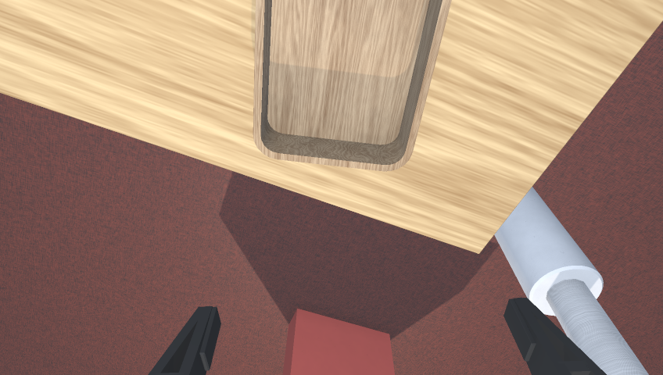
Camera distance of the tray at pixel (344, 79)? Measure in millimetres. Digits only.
387
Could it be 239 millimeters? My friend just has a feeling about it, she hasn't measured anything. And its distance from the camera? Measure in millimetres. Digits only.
387
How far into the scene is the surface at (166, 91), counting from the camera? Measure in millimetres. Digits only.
398
